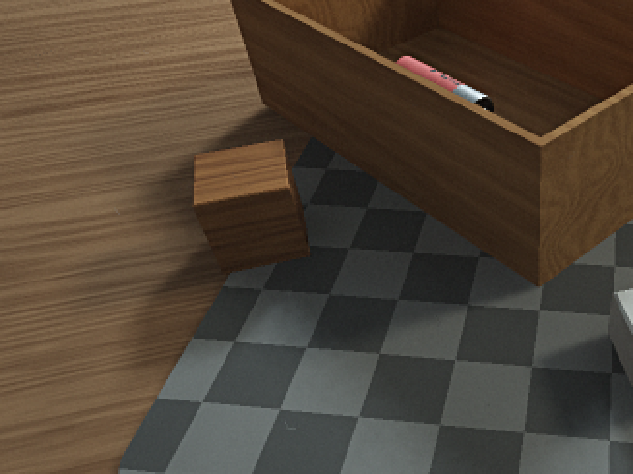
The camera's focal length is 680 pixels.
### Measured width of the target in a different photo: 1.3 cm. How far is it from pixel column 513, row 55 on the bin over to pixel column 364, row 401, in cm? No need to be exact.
26 cm

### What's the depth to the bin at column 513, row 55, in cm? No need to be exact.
41 cm

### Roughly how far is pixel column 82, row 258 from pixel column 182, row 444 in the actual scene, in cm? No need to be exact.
13 cm

